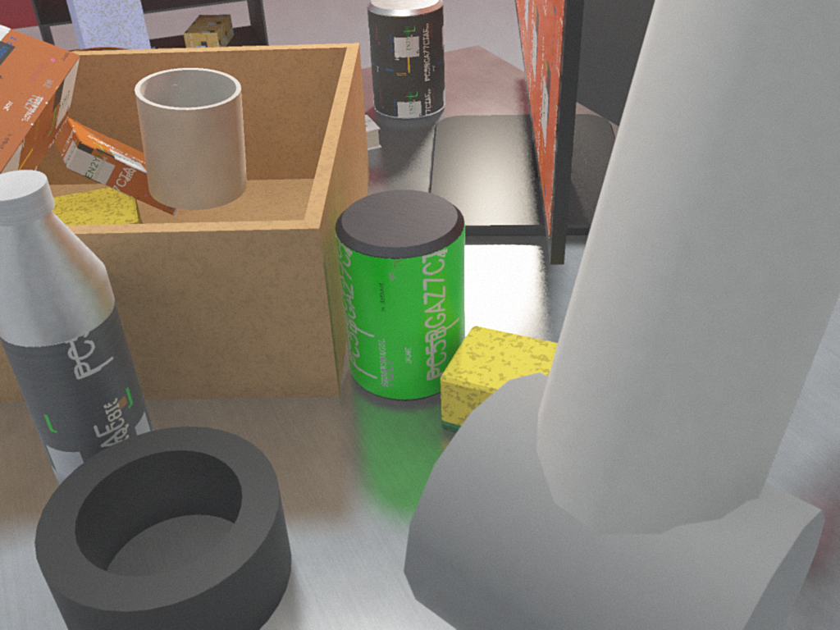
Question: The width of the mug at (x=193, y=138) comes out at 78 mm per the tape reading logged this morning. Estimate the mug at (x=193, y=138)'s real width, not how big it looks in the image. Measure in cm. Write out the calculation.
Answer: Real span = 7.8 cm (from the question)
Answer: 7.8 cm
